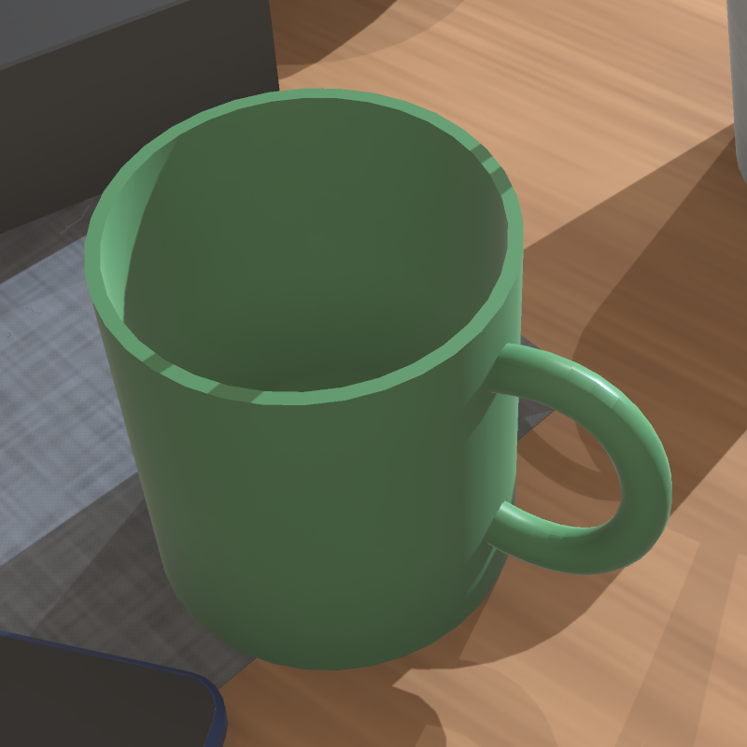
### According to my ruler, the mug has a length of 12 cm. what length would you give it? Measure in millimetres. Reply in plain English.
The span of the mug along its longest direction is 120 mm.

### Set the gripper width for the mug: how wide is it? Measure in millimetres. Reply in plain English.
The width of the mug is 83 mm.

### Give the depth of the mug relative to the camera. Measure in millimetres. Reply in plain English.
In camera coordinates, the mug has a depth of 376 mm.

